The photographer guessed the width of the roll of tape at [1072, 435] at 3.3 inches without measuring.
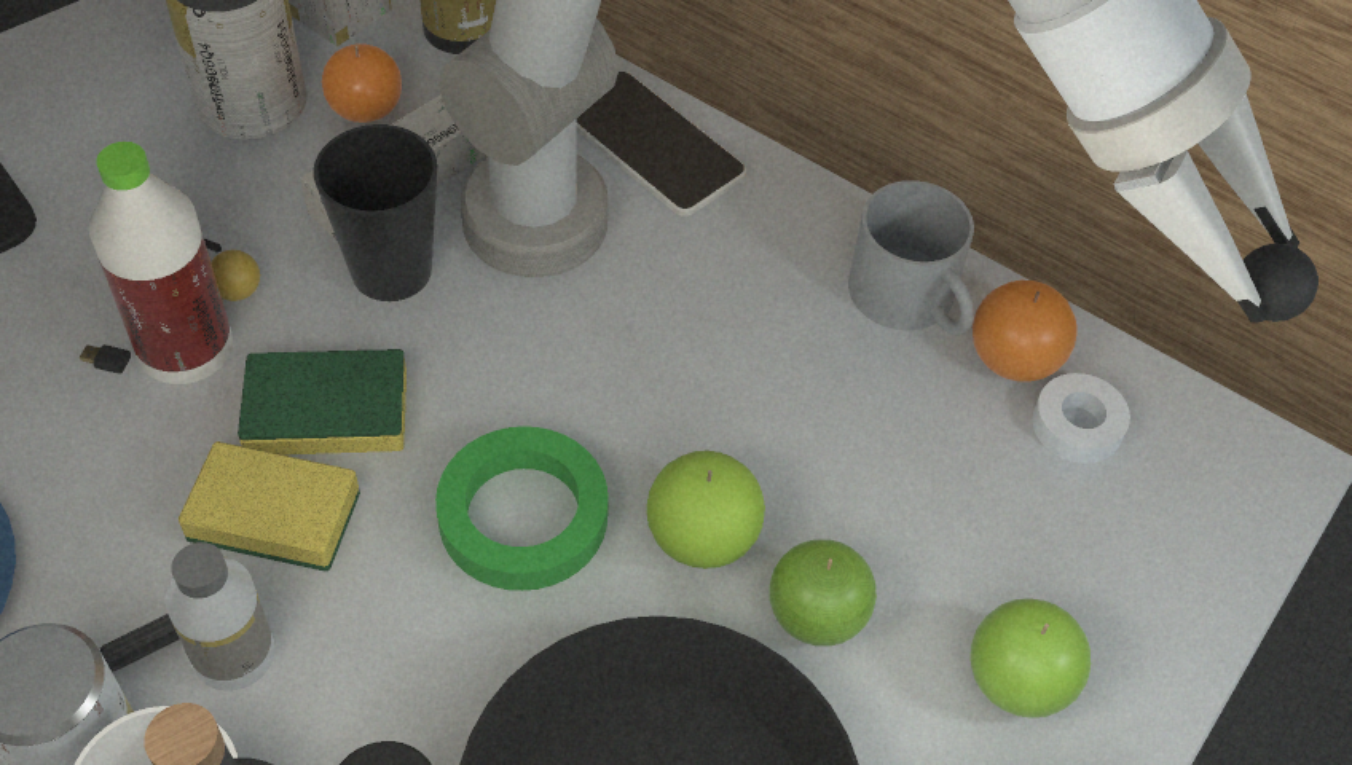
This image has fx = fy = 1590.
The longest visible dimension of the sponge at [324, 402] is 4.5 inches.
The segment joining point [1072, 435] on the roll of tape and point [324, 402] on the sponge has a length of 20.6 inches.
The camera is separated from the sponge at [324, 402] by 43.3 inches.
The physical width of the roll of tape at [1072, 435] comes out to 2.5 inches.
